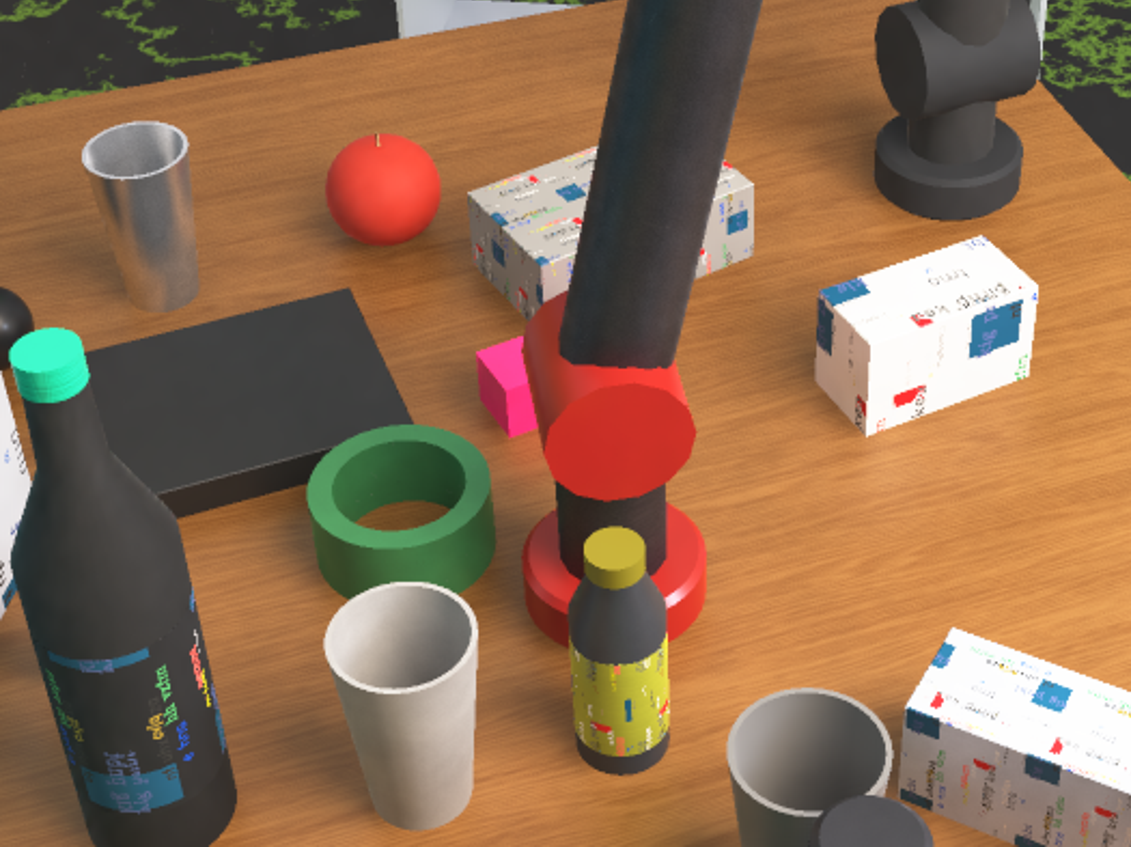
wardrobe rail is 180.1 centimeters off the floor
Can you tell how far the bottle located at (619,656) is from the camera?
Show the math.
Actual size ≈ 4.7 cm
Opposite edges: (572, 652), (666, 649)
Apparent size = √((666 - 572)² + (652 - 649)²) = 94 px
Focal length ≈ 2120 px
Distance = focal length × actual size / apparent size = 2120 × 4.7 / 94 = 106.0 cm
